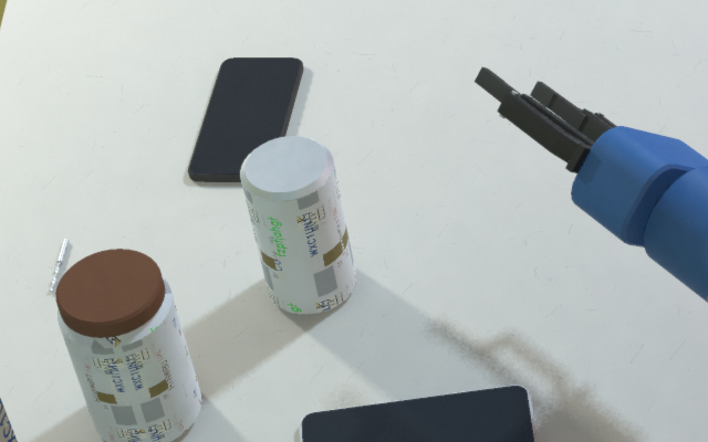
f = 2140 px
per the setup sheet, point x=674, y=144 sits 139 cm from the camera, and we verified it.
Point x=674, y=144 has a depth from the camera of 139 cm.
